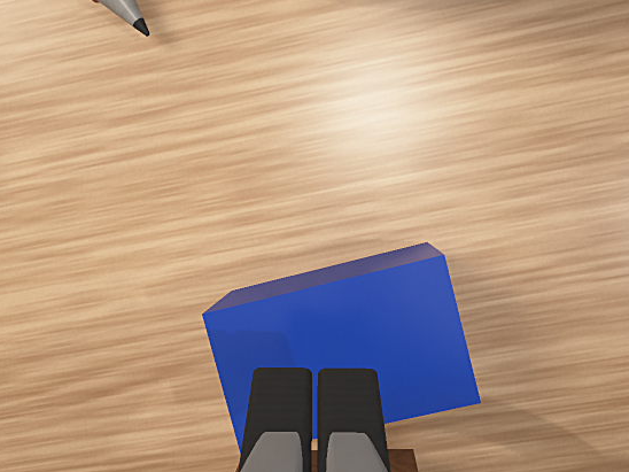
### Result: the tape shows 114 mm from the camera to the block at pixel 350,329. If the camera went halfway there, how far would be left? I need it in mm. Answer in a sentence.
That comes to 57 mm.

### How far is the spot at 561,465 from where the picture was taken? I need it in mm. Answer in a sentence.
It's 141 mm away.

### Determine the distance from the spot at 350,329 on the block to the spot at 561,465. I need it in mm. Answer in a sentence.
It comes to 72 mm.

